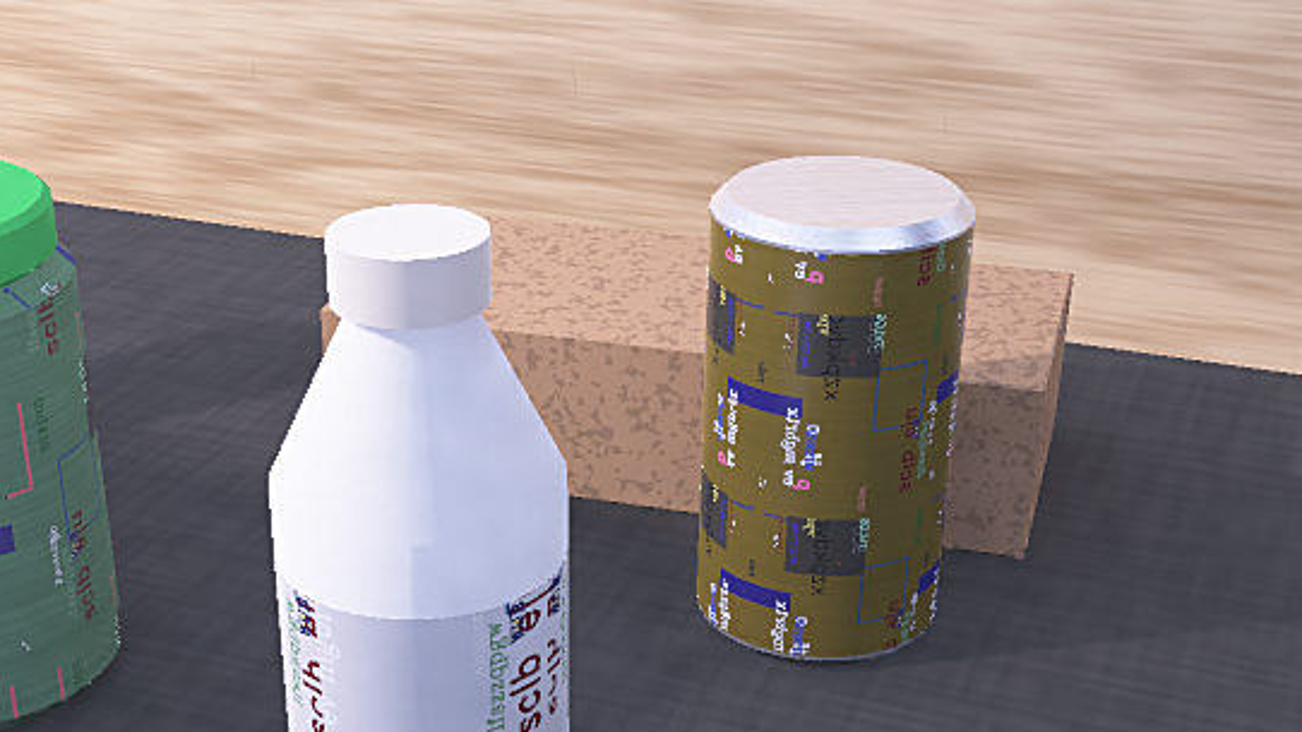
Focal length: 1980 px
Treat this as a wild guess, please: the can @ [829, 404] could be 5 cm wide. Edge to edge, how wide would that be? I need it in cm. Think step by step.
Distance from the camera ≈ 50.8 cm
Edges: (704, 405), (954, 414)
Apparent span = √((954 - 704)² + (414 - 405)²) = 250 px
True span = distance from the camera × apparent span / focal length = 50.8 × 250 / 1980 = 6.4 cm
